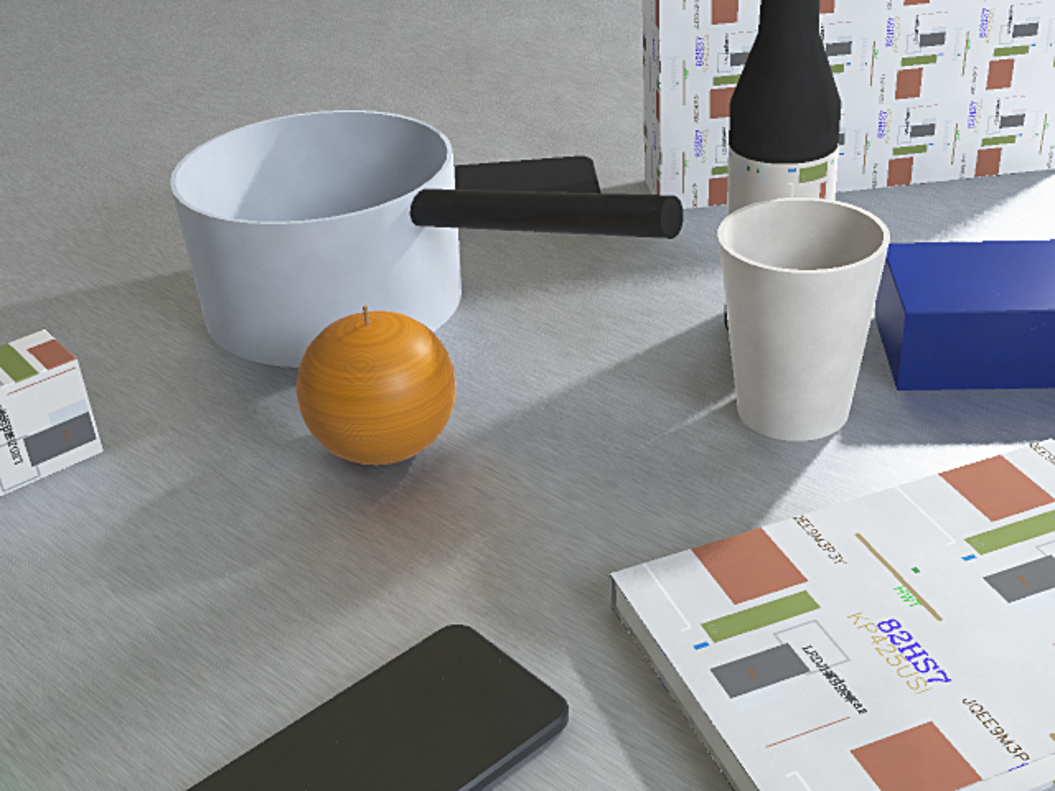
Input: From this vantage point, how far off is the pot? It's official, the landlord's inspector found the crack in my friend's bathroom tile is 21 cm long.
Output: 75.9 cm
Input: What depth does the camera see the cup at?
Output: 65 cm
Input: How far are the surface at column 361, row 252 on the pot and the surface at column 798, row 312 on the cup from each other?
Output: 25.4 cm
